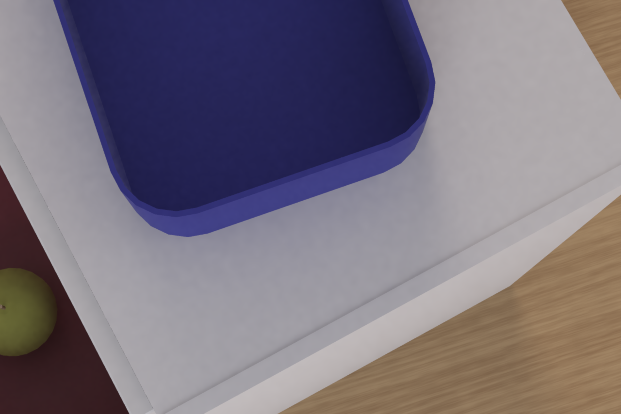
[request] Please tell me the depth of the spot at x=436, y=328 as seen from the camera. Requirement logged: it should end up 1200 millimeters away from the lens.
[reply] 1155 millimeters
